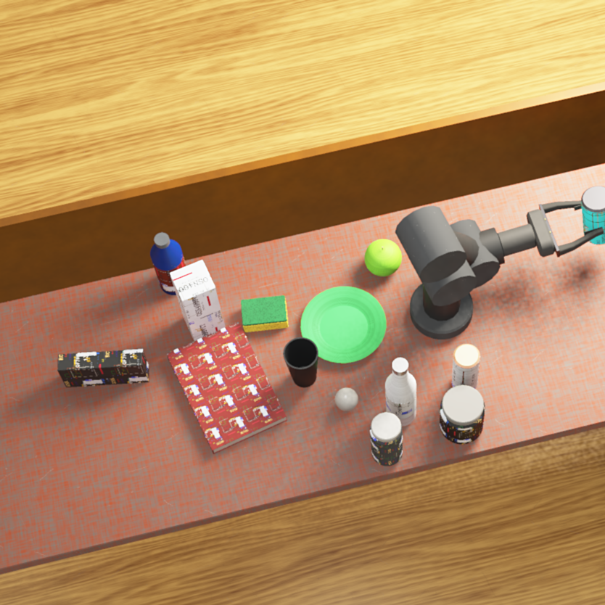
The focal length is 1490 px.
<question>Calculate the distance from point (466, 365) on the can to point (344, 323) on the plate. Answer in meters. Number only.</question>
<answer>0.32</answer>
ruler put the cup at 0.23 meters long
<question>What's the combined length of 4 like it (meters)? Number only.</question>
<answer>0.92</answer>
